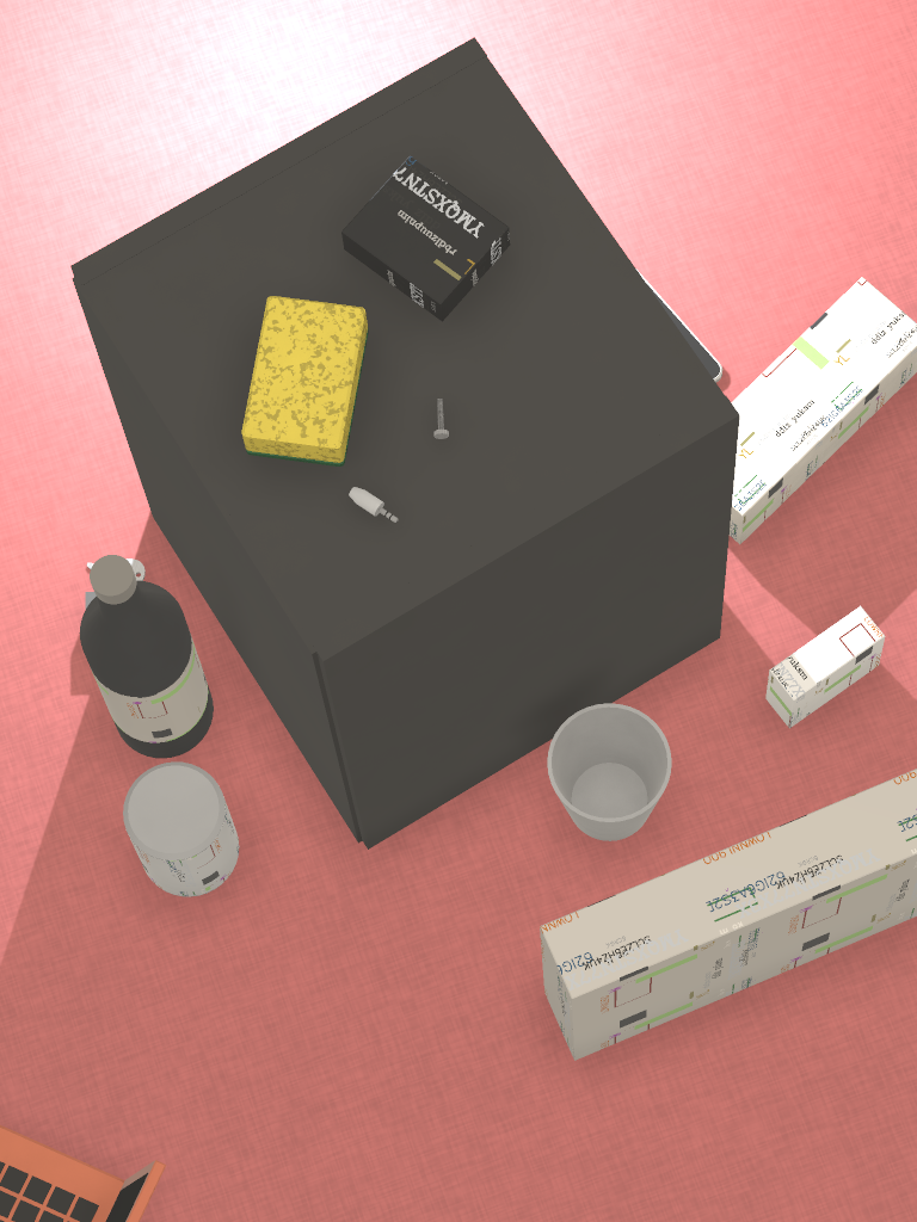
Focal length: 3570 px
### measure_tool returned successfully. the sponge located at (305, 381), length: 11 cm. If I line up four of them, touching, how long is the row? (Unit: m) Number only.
0.44

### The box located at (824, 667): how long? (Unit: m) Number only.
0.11

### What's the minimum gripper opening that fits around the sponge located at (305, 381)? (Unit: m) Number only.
0.07

